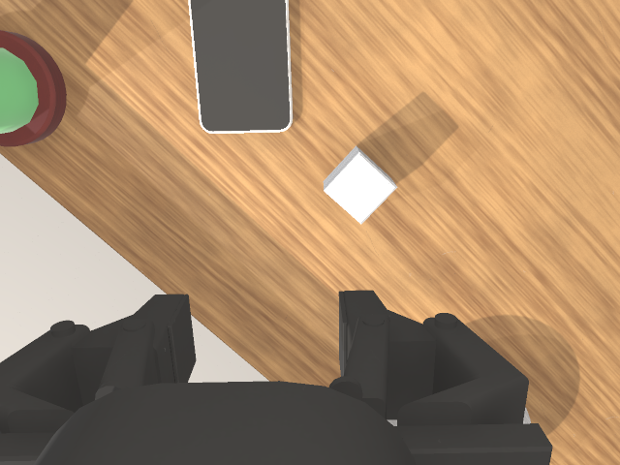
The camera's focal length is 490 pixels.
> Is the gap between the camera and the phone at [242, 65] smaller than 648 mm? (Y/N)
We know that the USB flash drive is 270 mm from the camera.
Y
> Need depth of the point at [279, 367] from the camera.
475 mm
